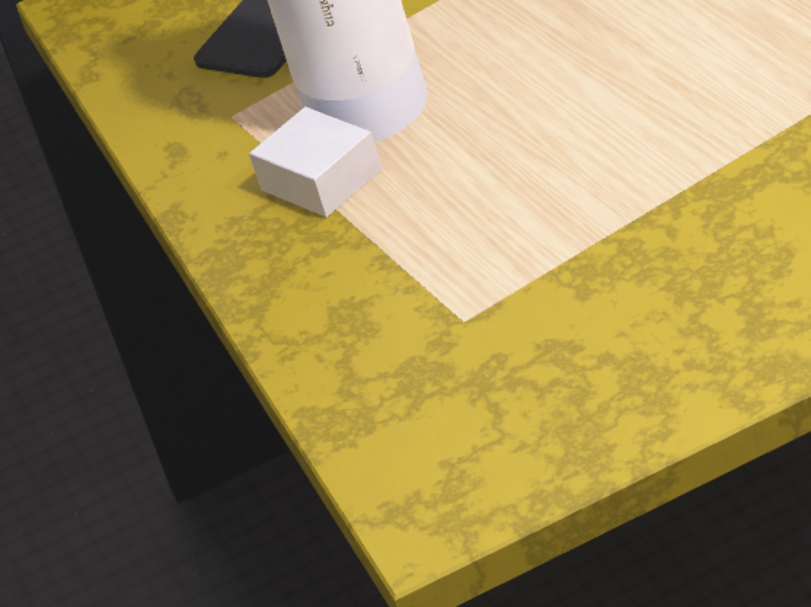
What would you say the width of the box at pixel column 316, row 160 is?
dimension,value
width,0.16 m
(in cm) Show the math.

Physical size: about 16.0 cm (as stated)
So the width is 16.0 cm.
